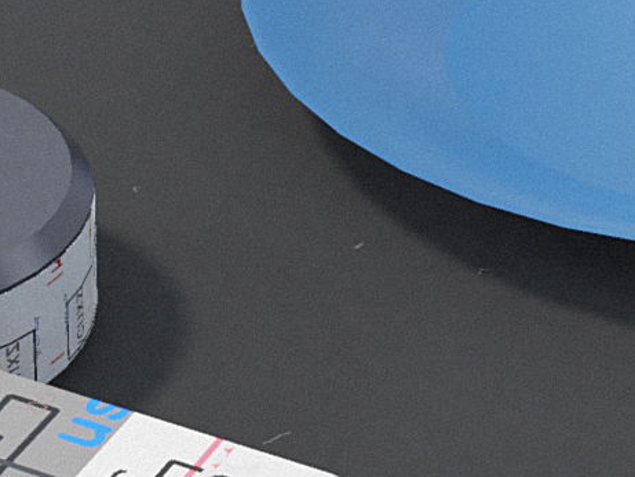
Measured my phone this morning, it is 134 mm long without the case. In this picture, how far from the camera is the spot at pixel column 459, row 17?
756 mm

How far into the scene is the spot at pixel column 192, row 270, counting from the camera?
679 mm

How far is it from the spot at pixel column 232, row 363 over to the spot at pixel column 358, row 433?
32 mm

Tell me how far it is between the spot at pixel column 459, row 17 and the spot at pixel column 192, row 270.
109 mm

